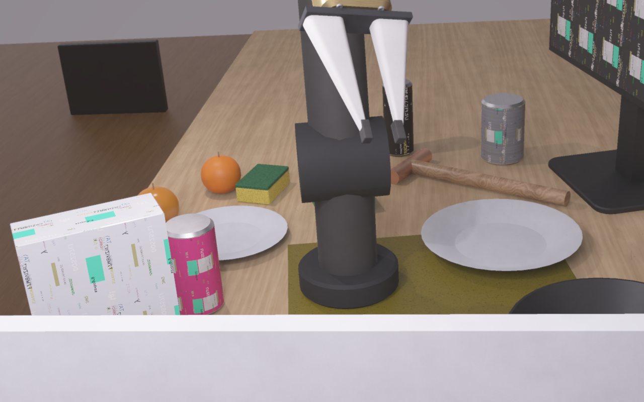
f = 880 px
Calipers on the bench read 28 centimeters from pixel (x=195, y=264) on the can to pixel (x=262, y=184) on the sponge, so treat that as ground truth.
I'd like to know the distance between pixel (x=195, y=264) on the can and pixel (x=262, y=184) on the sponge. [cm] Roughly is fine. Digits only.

28

